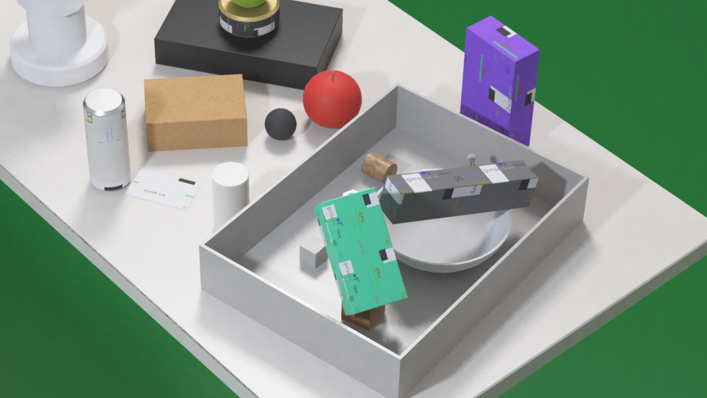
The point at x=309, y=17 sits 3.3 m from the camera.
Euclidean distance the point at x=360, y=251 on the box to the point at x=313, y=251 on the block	0.2 m
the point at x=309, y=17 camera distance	3.3 m
